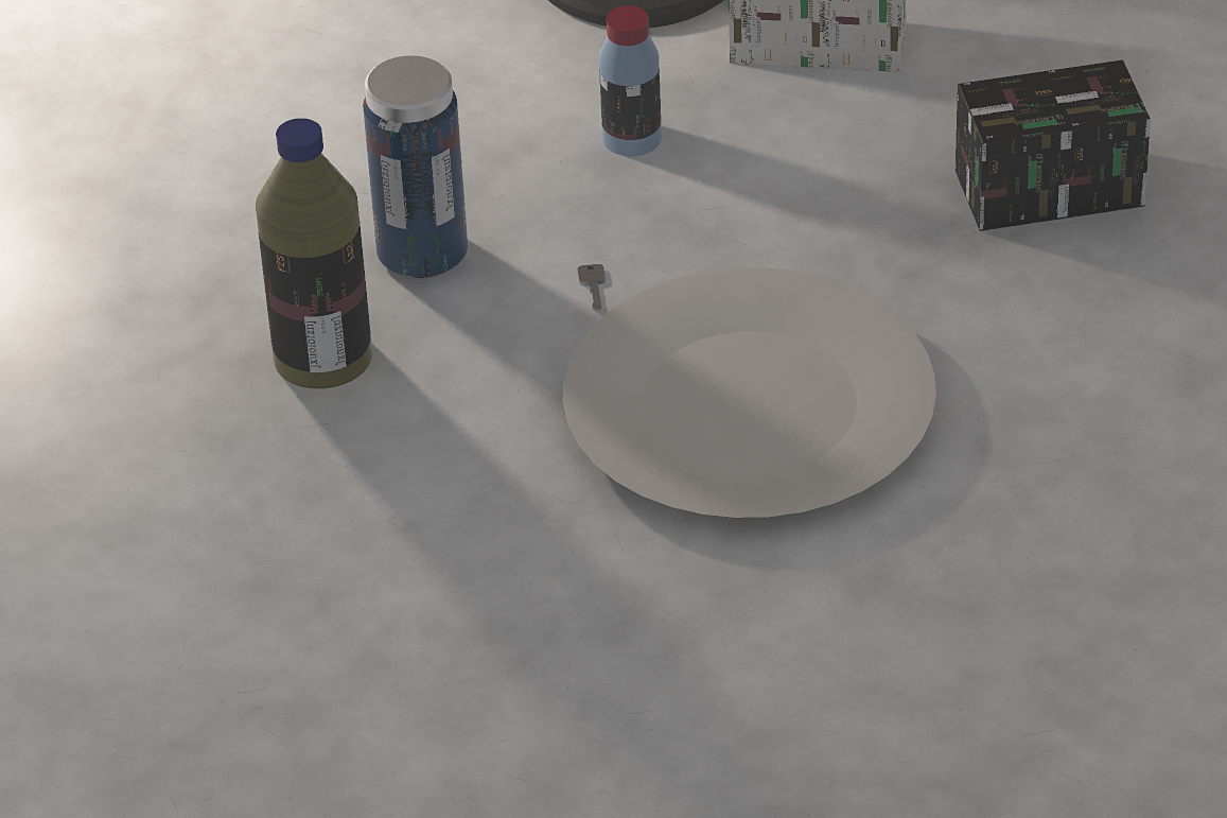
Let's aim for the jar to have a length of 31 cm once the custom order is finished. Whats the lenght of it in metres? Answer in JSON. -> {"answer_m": 0.16}
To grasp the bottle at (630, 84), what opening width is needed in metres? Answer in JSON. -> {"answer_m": 0.04}
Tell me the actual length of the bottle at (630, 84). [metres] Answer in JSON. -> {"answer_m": 0.11}
